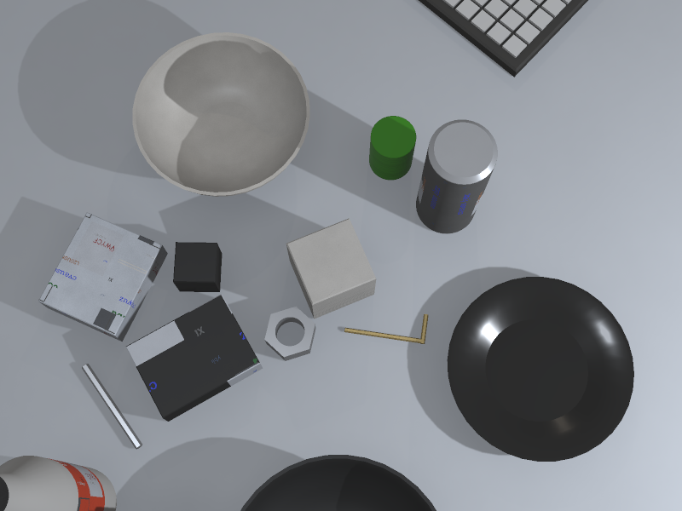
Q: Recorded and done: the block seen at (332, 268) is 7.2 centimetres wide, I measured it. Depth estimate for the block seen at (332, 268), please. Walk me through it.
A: True size ≈ 7.2 cm (given)
Edge pixels: (298, 282), (365, 254)
Size in the image = √((365 − 298)² + (282 − 254)²) = 73 px
Focal length ≈ 940 px
Distance from the camera = focal length × true size / size in the image = 940 × 7.2 / 73 = 92.7 cm
